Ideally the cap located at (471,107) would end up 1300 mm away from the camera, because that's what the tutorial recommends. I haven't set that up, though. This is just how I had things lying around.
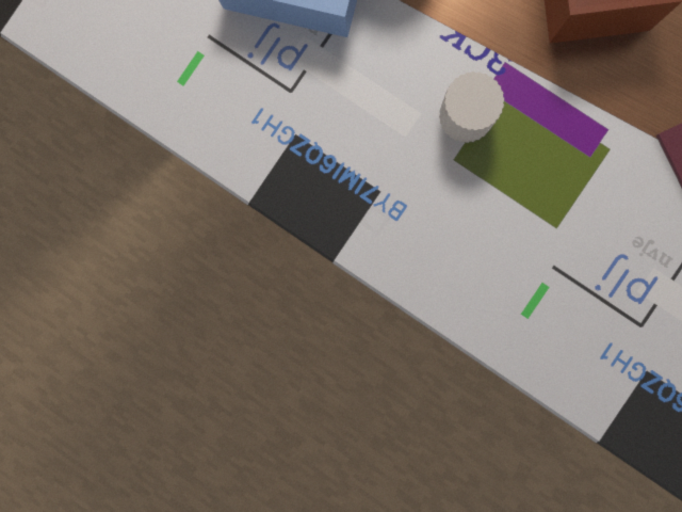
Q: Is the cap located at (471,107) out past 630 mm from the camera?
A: No.
